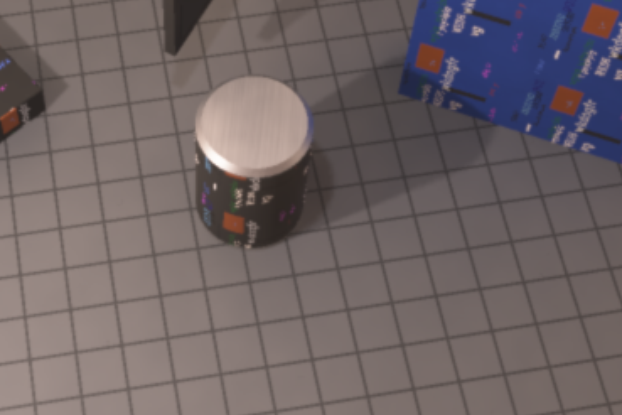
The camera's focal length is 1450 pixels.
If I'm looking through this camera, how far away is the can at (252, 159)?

885 mm

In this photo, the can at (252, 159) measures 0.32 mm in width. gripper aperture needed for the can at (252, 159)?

Roughly 70 mm. The 0.32 mm figure must have the wrong number or unit.

